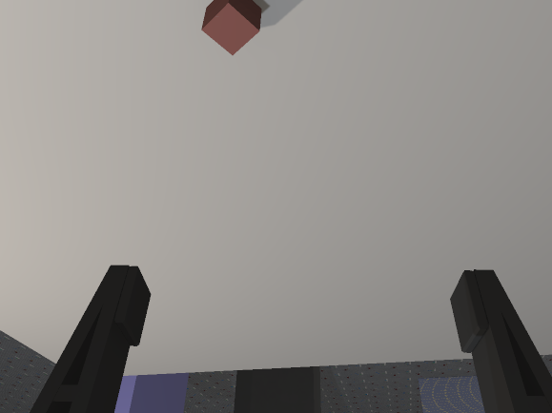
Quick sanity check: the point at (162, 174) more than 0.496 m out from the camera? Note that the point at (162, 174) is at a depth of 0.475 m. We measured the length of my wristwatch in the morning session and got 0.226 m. No.
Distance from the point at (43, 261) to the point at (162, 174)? ~0.257 m.
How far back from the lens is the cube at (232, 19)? ~0.309 m.
